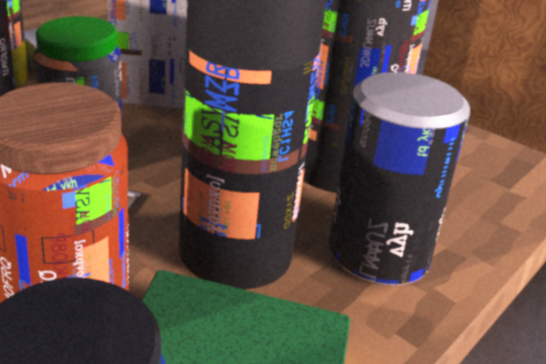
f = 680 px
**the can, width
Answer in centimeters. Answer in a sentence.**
It's about 6.3 cm across.

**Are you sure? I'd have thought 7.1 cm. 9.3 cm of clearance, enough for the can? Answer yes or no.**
Yes.

